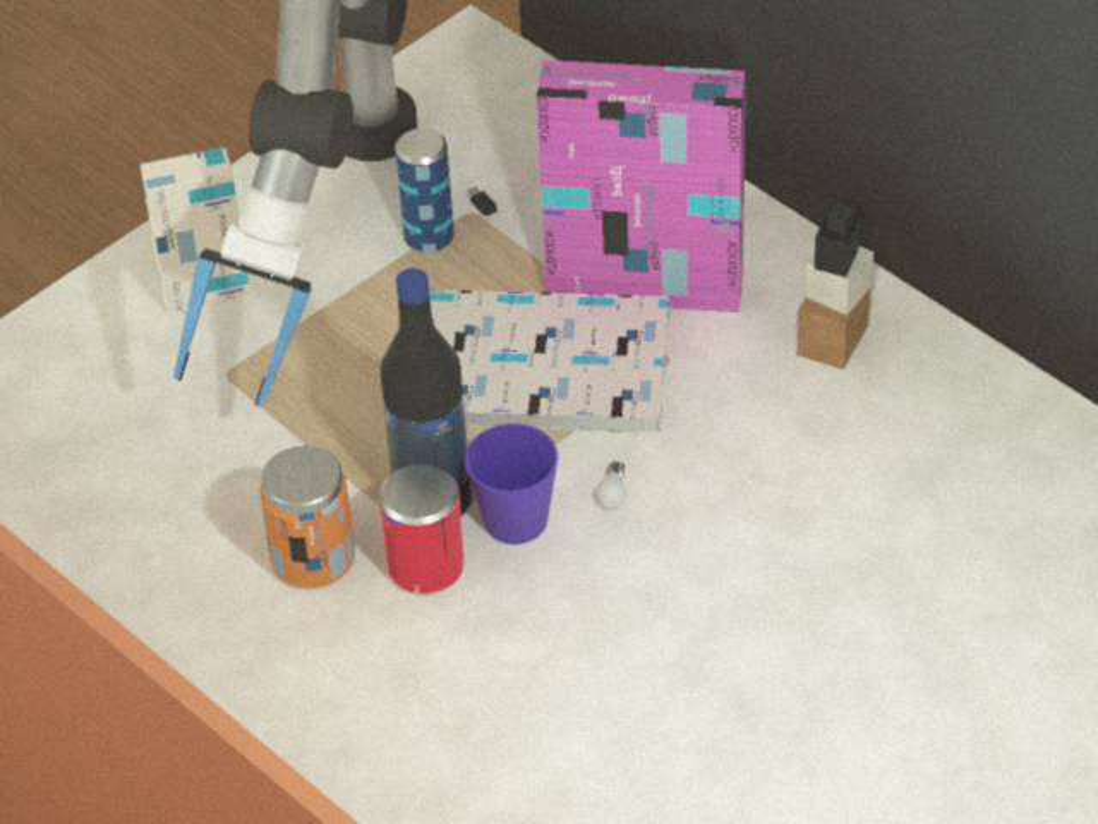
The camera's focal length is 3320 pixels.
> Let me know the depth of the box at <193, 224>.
3.33m.
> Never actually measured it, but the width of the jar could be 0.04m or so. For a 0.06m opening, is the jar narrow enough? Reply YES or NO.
NO.
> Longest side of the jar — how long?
0.14m.
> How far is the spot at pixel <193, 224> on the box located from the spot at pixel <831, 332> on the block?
0.65m.
